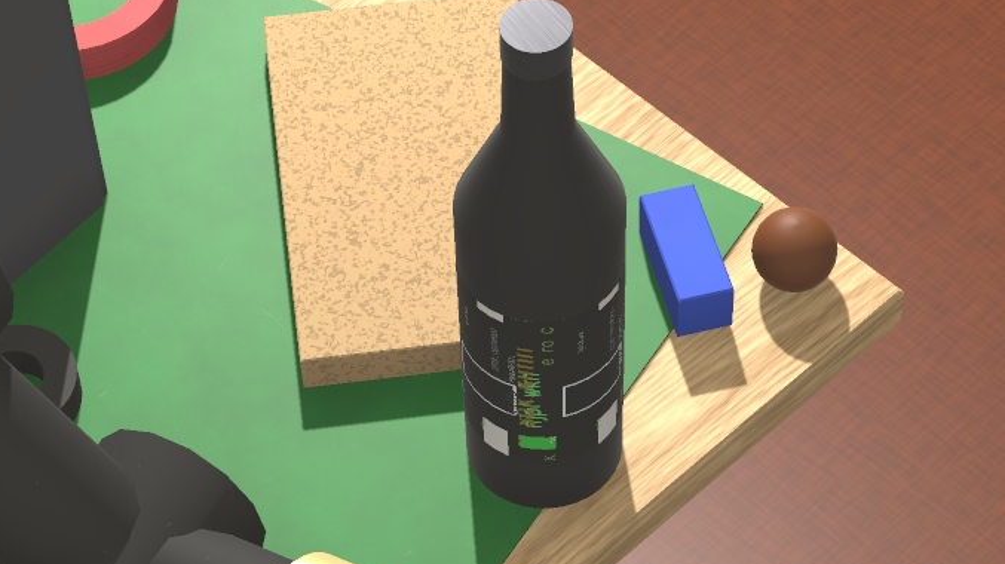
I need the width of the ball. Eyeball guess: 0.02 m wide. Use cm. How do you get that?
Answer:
Distance ≈ 147.2 cm
Endpoints: (751, 249), (836, 249)
Size in pixels = 836 − 751 = 85 px
Focal length ≈ 2970 px
True size = distance × size in pixels / focal length = 147.2 × 85 / 2970 = 4.2 cm
